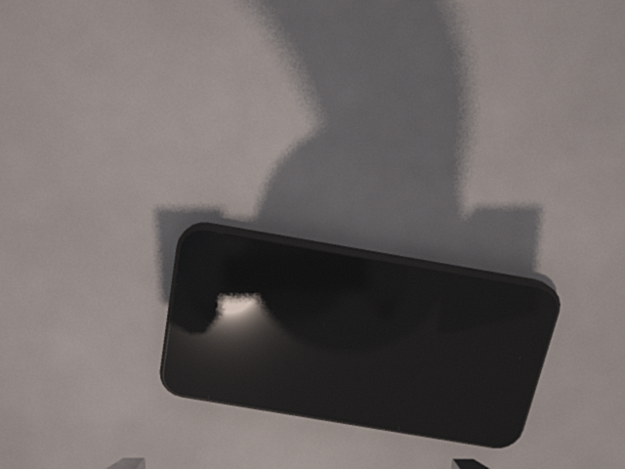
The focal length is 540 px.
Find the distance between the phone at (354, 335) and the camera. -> Looks like 20.6 centimeters.
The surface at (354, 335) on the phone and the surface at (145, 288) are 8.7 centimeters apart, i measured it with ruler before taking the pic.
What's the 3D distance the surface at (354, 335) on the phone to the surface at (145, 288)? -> According to the information above, 8.7 centimeters.
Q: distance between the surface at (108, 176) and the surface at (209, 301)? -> It comes to 6.3 centimeters.
